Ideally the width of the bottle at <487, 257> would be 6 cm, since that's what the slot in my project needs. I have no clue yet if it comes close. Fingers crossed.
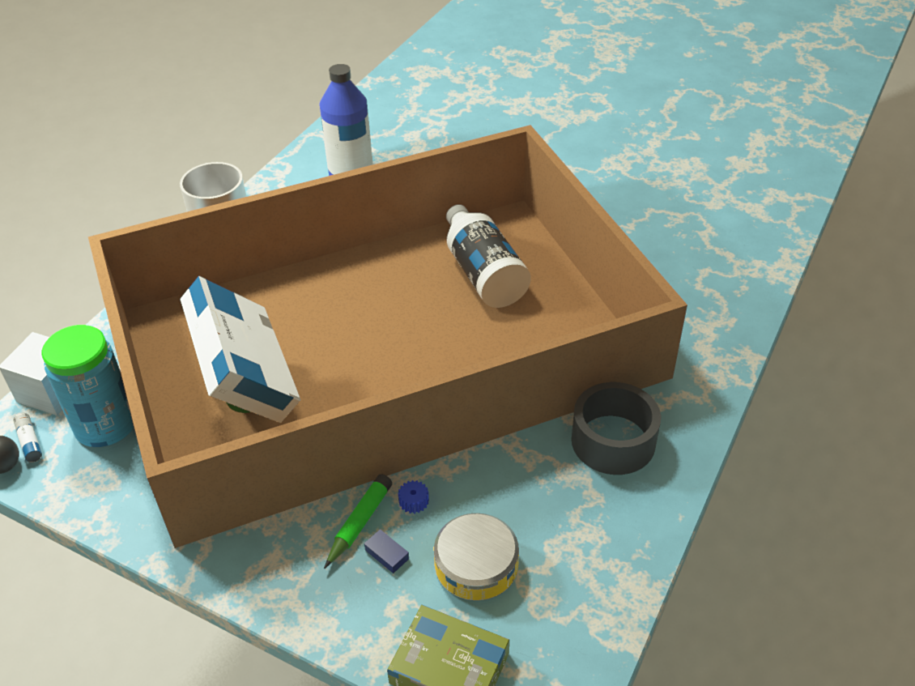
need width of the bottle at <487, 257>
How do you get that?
Distance ≈ 126.2 cm
Edges: (462, 268), (505, 239)
Size in pixels = √((505 - 462)² + (268 - 239)²) = 52 px
Focal length ≈ 990 px
Real size = distance × size in pixels / focal length = 126.2 × 52 / 990 = 6.6 cm
